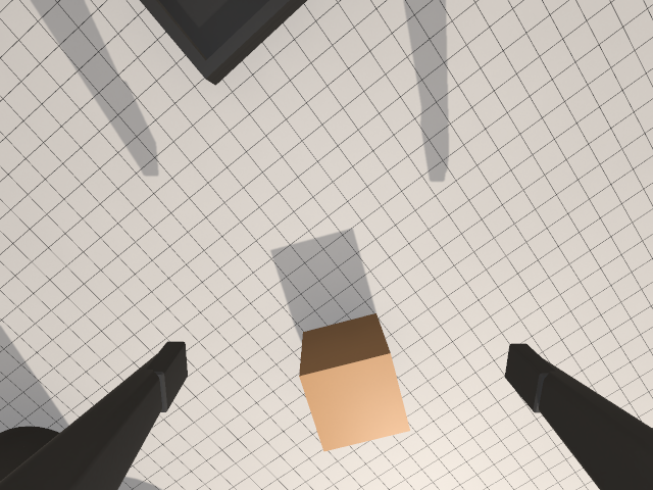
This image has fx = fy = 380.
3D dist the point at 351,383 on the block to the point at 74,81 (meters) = 0.147
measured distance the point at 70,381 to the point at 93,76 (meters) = 0.128
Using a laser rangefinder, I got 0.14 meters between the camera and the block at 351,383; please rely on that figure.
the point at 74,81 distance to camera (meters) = 0.145
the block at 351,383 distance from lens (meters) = 0.14
